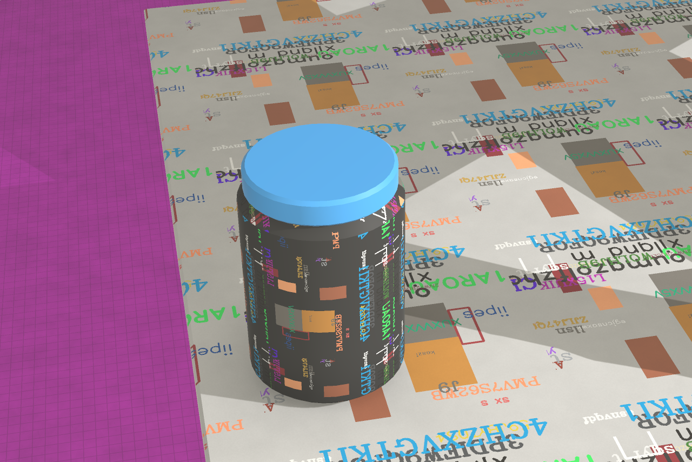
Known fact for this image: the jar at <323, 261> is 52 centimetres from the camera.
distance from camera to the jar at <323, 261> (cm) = 52
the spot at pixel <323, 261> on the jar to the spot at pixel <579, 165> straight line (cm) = 27
